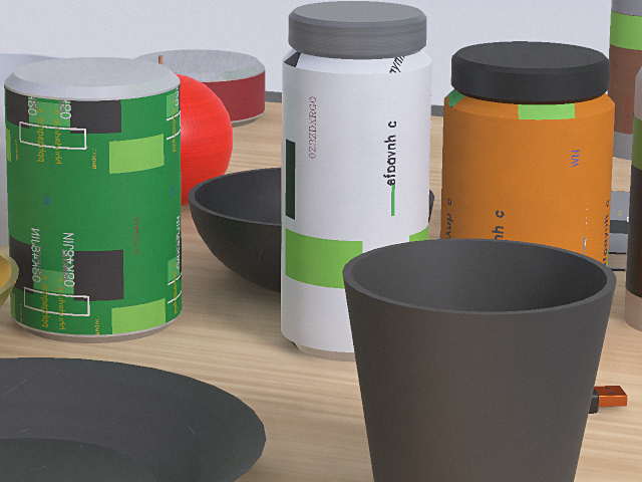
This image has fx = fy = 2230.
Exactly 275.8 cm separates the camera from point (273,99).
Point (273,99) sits 275.8 cm from the camera.
